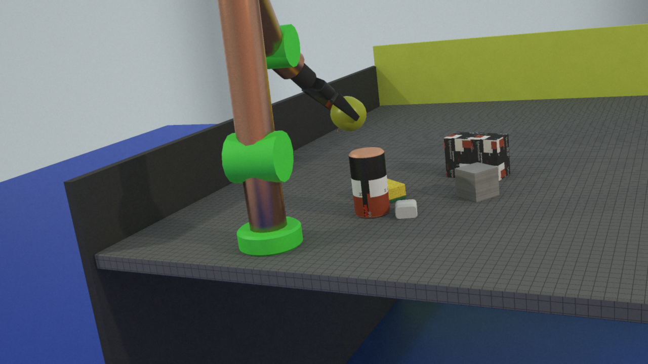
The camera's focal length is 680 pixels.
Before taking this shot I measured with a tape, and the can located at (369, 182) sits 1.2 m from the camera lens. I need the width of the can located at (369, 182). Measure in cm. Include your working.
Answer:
Distance ≈ 120.0 cm, as given
Edges: (352, 184), (386, 181)
Apparent span = √((386 - 352)² + (184 - 181)²) = 34 px
True span = distance · apparent span / focal length = 120.0 · 34 / 680 = 6.0 cm
